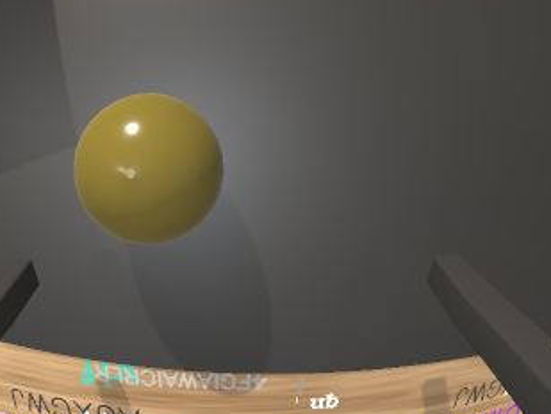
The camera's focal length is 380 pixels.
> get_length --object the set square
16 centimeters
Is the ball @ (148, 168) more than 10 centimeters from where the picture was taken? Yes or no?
No.
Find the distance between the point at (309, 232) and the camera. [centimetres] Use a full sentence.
The distance from the camera to the point at (309, 232) is 12 centimeters.
